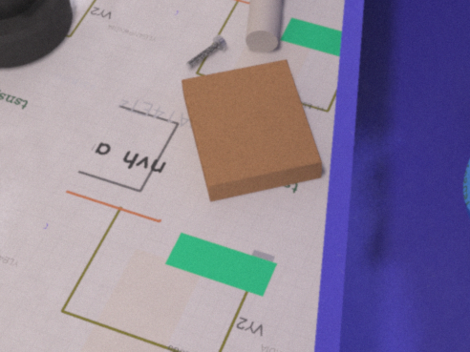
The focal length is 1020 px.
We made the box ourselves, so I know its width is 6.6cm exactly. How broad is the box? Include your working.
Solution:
True size ~ 6.6 cm (as stated)
Answer: 6.6 cm
